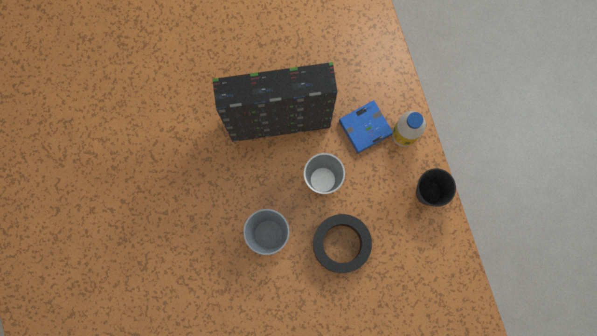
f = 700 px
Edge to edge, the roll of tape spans 115 millimetres.
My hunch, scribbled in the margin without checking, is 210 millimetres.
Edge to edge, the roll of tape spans 115 millimetres.
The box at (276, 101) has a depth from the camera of 1165 millimetres.
